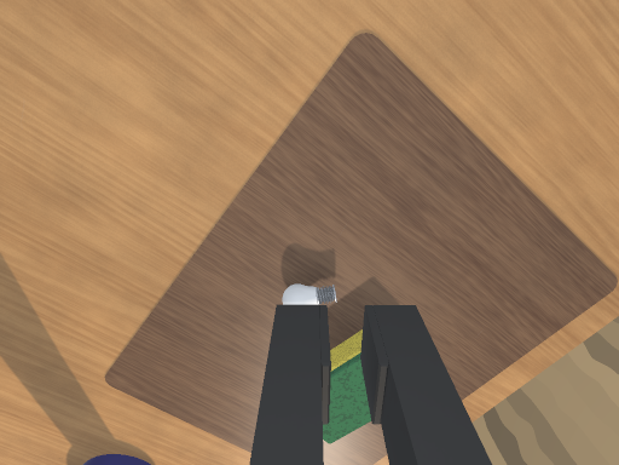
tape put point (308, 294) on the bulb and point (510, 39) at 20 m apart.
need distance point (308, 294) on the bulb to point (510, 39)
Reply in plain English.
20 m can't be right. It looks like about 20.1 centimetres.

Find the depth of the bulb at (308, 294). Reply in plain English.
Estimated at 23 centimetres.

